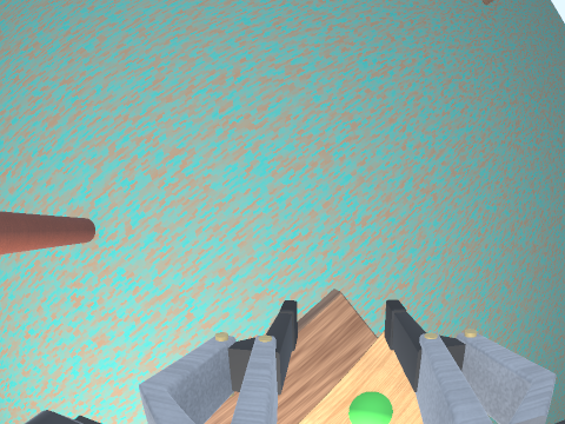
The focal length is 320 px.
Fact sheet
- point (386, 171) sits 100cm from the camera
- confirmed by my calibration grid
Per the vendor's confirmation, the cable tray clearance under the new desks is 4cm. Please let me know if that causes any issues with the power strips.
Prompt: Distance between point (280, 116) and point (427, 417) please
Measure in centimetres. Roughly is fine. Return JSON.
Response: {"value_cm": 93}

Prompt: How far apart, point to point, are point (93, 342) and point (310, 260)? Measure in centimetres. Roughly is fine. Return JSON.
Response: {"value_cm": 70}

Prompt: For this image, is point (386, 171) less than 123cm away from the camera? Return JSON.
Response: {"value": true}

